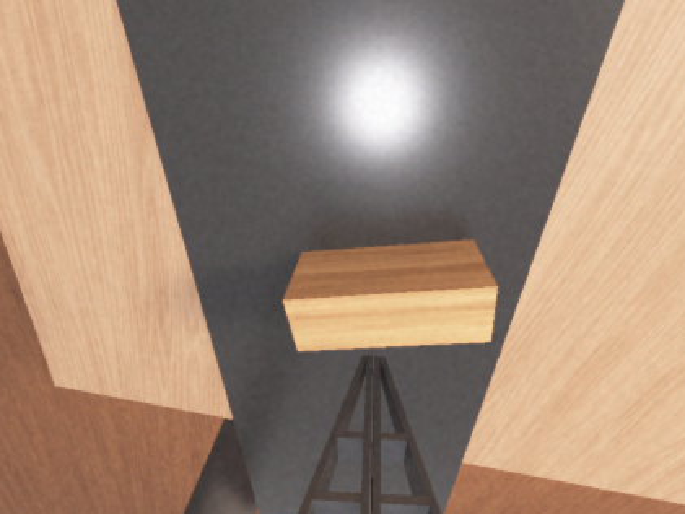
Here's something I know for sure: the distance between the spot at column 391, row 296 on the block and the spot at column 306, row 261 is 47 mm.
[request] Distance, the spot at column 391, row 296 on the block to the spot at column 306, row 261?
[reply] 47 mm
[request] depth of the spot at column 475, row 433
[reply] 222 mm
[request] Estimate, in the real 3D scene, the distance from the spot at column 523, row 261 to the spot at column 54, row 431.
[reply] 1859 mm
